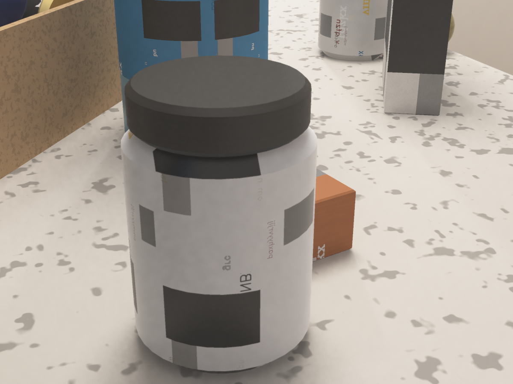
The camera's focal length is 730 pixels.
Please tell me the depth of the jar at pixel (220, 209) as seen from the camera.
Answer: 21.4 centimeters.
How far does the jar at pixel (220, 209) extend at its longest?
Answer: 10.7 centimeters.
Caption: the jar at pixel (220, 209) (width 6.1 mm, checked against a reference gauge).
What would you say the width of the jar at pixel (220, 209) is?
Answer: About 6.1 centimeters, going by the photo. Is 6.1 mm a typo?
